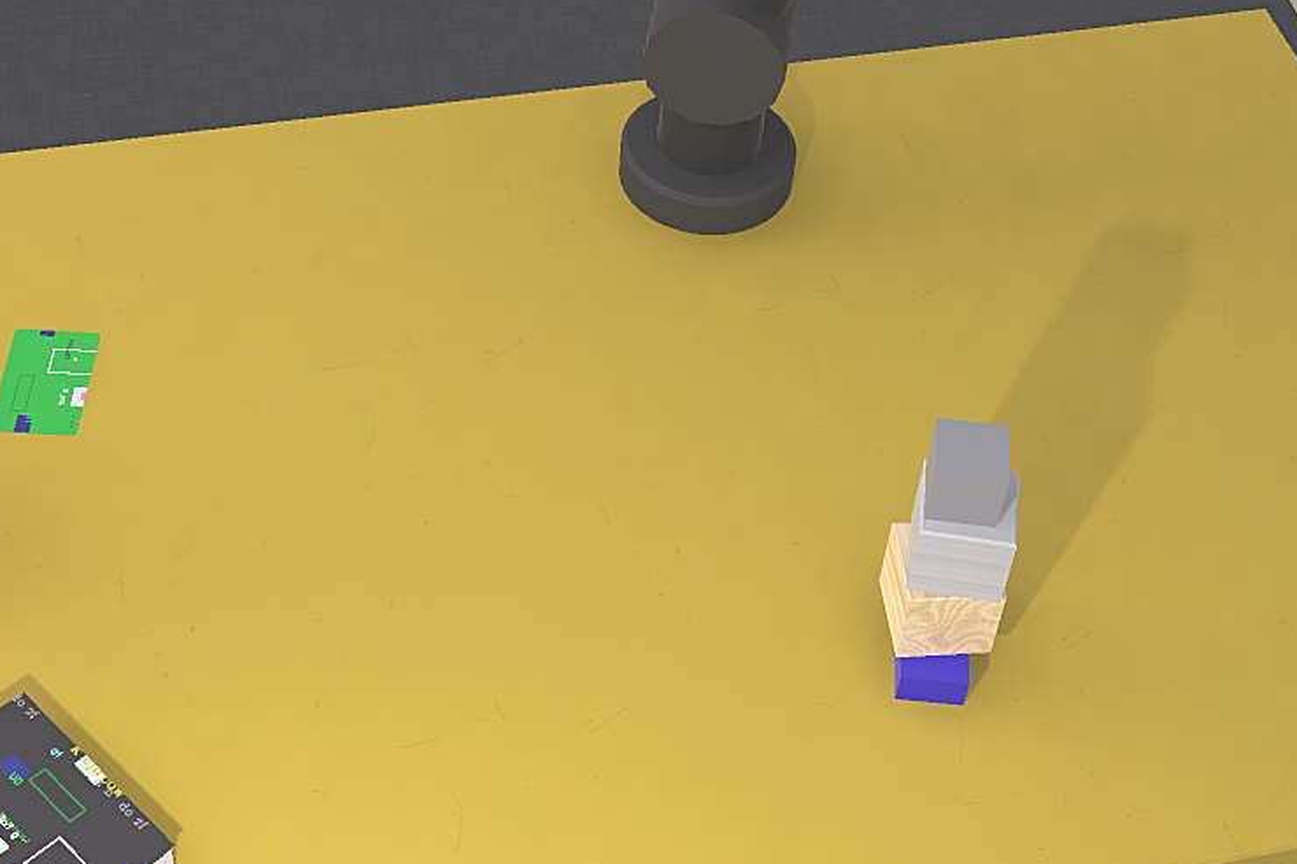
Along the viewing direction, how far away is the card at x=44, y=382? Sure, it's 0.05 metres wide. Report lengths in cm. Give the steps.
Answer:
True size = 5.0 cm (from the question)
Edges: (3, 372), (85, 392)
Size in pixels = √((85 − 3)² + (392 − 372)²) = 84 px
Focal length ≈ 2310 px
Depth = focal length × true size / size in pixels = 2310 × 5.0 / 84 = 137.5 cm
